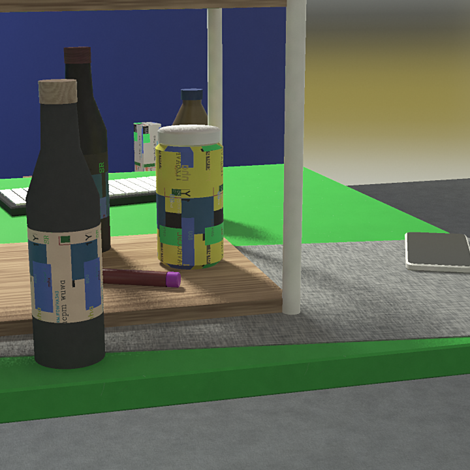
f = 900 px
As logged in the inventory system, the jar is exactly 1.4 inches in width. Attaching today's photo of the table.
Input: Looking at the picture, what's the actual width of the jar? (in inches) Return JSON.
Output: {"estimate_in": 1.4}
